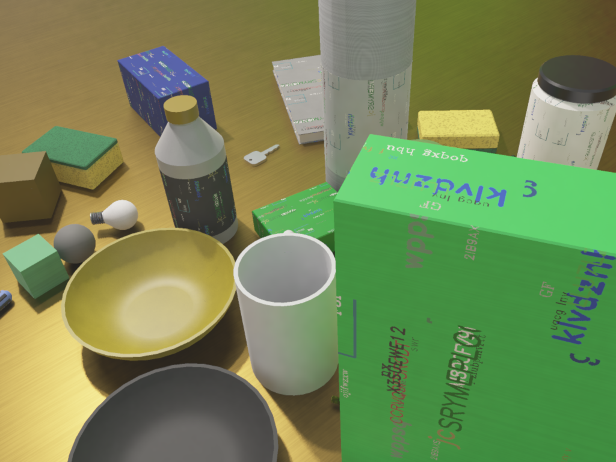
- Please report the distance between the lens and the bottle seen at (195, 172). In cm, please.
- 55.4 centimetres
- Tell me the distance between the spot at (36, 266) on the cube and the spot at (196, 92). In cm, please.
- 29.7 centimetres
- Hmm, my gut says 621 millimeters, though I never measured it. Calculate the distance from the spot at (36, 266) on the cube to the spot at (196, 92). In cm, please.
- 29.7 centimetres
